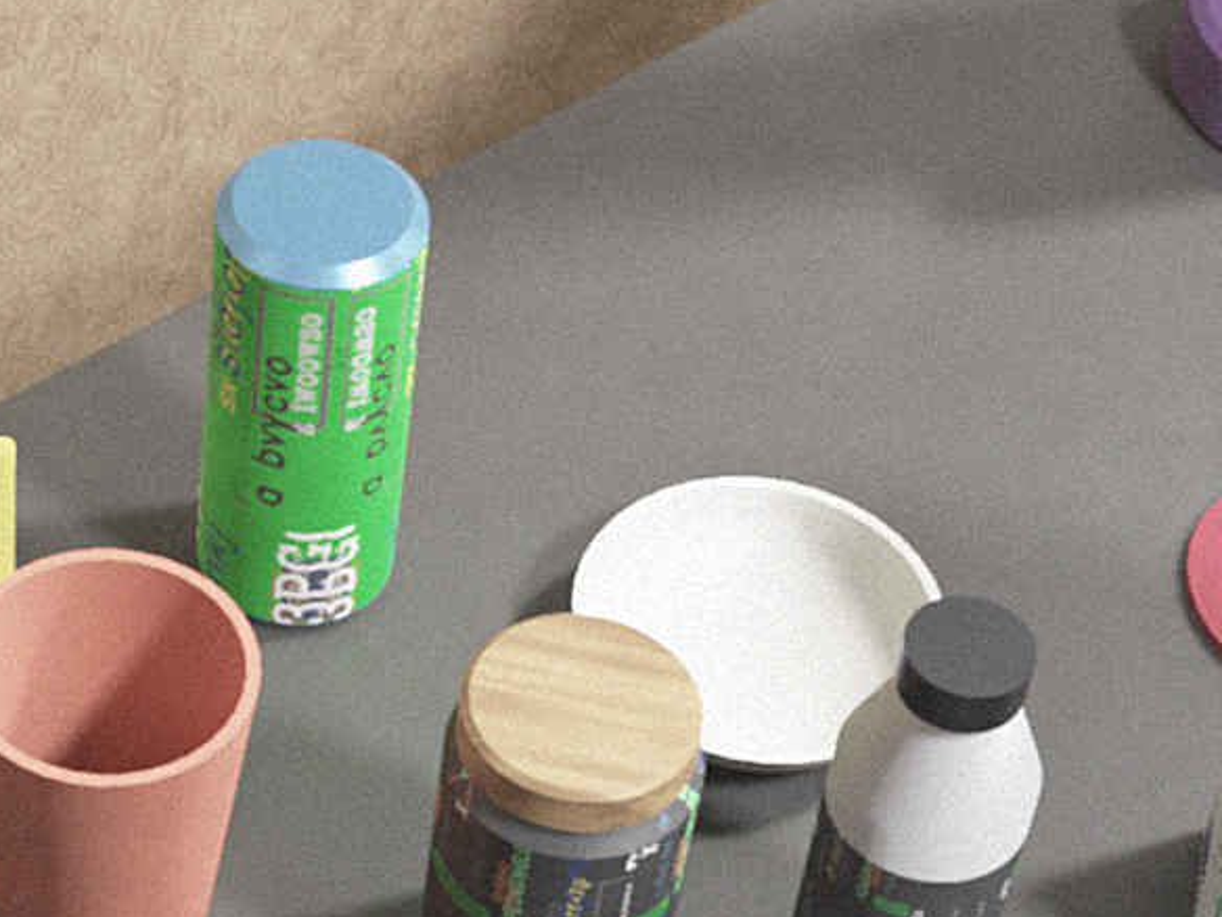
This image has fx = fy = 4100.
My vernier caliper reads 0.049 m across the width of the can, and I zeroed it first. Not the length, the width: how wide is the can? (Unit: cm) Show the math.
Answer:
Real size: about 4.9 cm (given)
No estimate is needed, so the answer is 4.9 cm.
